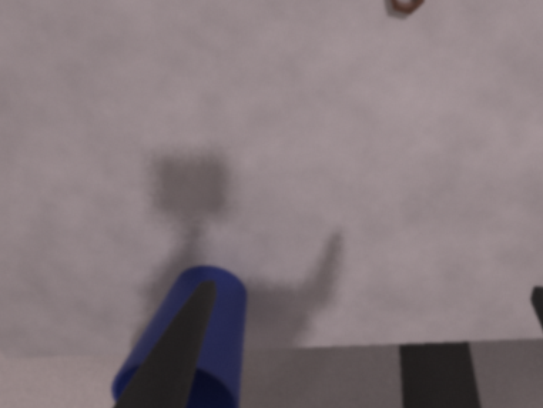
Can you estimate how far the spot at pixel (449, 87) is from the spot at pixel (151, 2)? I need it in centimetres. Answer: 19.7
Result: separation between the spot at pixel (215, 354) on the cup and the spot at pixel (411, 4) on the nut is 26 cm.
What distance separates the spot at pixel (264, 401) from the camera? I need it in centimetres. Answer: 188.7
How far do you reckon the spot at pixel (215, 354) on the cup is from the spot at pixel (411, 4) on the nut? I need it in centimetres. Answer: 26
